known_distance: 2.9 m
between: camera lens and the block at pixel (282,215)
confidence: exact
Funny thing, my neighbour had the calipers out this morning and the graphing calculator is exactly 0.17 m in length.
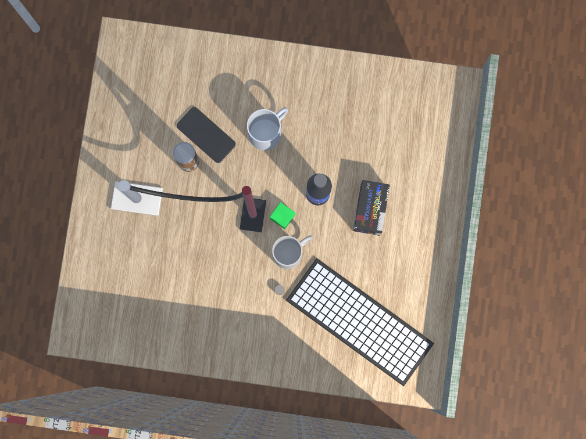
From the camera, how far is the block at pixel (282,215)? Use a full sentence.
The scene depth at the block at pixel (282,215) is 2.9 m.
